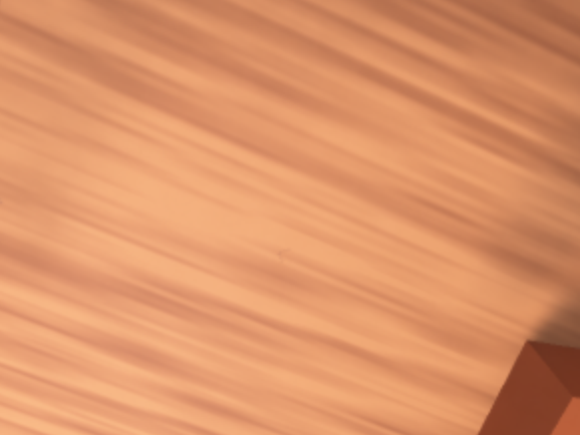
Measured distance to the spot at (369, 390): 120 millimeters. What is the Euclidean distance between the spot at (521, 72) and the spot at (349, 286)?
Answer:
41 millimeters.
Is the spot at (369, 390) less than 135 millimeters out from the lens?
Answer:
Yes.
